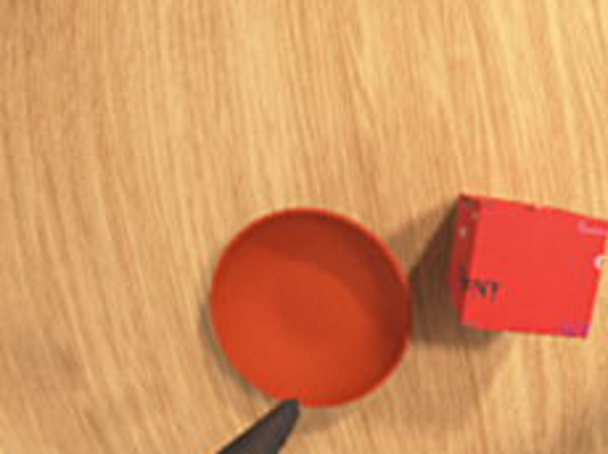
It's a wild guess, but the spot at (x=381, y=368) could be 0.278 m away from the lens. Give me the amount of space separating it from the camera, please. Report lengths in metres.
0.316 m
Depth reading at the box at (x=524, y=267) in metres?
0.224 m
